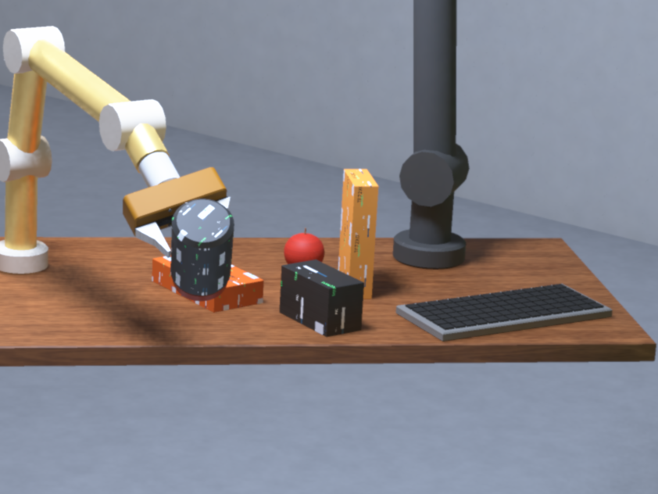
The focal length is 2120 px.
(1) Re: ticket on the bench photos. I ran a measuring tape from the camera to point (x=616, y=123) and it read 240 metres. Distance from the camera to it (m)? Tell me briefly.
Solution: That 240 metres doesn't fit this picture. I'd estimate 6 metres.
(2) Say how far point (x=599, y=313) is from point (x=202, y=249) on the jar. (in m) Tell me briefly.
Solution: ~0.7 metres
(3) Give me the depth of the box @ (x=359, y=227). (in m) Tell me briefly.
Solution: I'd say 3.2 metres.
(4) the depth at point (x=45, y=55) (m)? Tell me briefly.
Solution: It's about 3.1 metres away.
